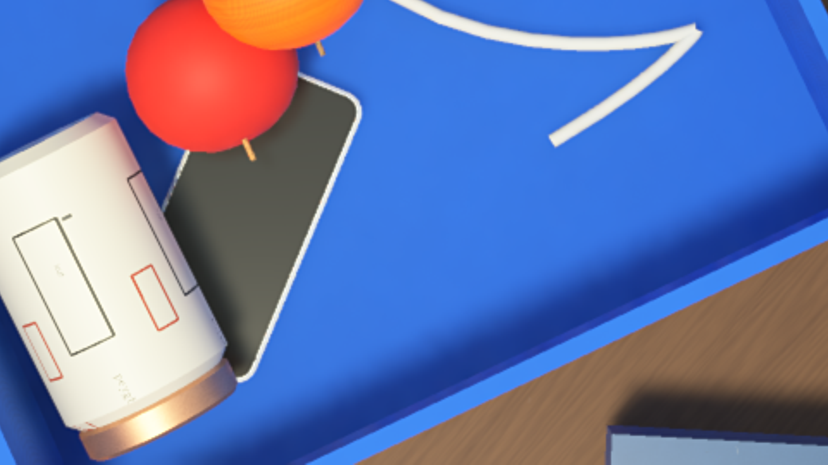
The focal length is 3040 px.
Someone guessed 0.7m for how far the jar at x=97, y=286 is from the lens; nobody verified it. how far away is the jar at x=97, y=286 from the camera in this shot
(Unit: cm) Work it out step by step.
Physical size ≈ 7.7 cm
Edge pixels: (19, 328), (179, 248)
Size in the image = √((179 - 19)² + (328 - 248)²) = 179 px
Depth = focal length × physical size / size in the image = 3040 × 7.7 / 179 = 130.8 cm
